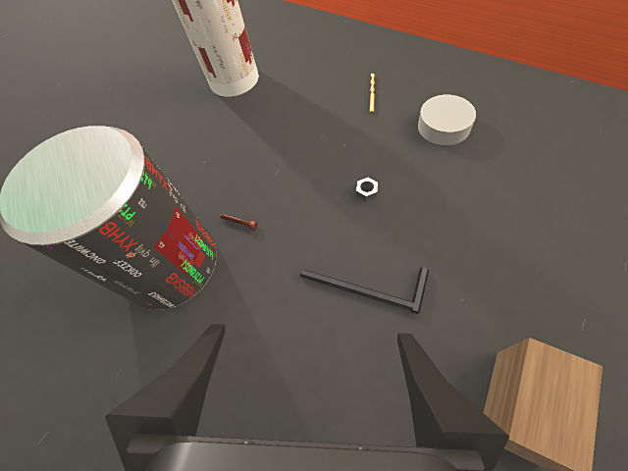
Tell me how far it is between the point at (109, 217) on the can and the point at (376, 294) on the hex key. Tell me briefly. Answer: It comes to 16 cm.
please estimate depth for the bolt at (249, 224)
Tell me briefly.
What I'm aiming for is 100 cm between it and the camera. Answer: Depth: 26 cm.
